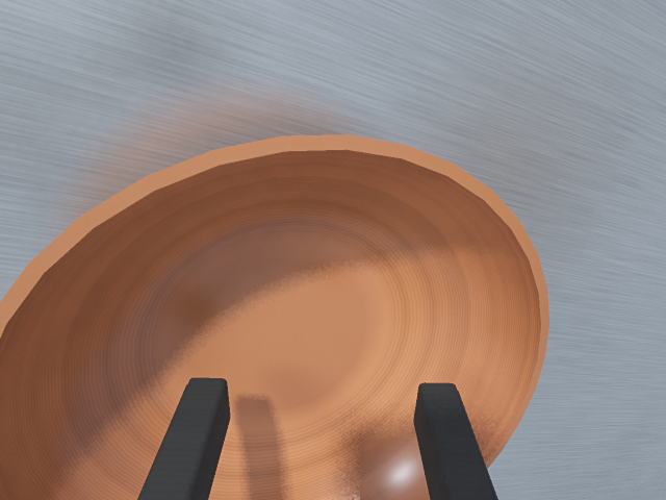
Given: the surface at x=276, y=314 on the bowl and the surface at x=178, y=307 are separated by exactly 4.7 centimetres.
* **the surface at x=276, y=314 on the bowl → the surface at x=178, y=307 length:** 4.7 centimetres
